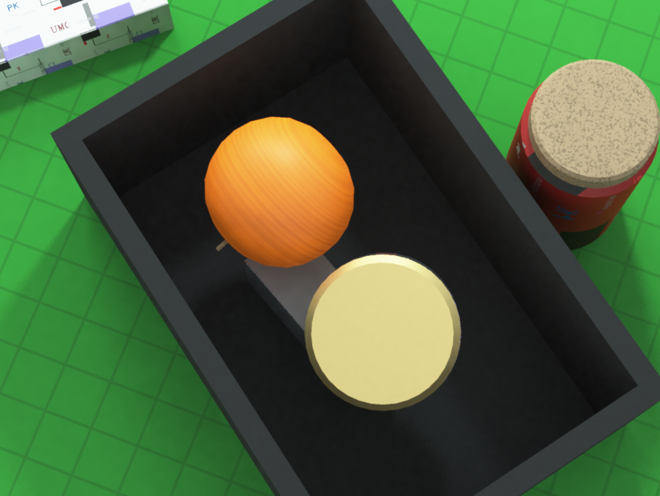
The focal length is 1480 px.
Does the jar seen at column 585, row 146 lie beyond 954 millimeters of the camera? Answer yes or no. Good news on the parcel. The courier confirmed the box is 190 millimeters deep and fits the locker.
no
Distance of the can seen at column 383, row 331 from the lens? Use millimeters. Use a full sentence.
The can seen at column 383, row 331 sits 802 millimeters from the camera.
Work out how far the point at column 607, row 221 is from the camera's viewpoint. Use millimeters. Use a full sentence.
The depth of the point at column 607, row 221 is 871 millimeters.
